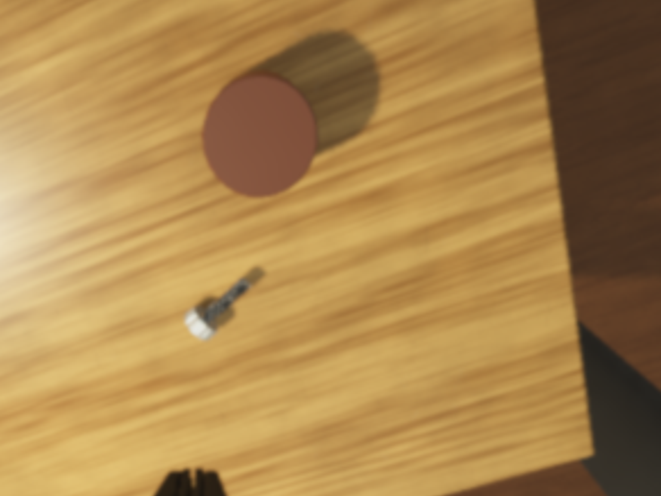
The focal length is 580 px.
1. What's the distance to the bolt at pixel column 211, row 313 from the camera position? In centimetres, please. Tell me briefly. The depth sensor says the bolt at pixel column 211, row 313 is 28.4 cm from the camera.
The distance from the camera to the bolt at pixel column 211, row 313 is 28.4 cm.
